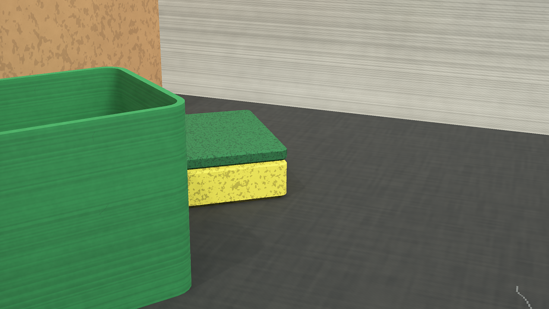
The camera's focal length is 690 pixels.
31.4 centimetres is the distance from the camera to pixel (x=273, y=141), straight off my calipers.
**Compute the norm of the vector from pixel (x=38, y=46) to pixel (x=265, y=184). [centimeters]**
12.3 centimetres

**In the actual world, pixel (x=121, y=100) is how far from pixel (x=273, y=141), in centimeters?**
7.8 centimetres

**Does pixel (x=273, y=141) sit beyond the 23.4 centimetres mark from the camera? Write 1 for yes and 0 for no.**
1

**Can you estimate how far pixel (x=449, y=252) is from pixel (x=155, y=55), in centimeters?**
24.1 centimetres

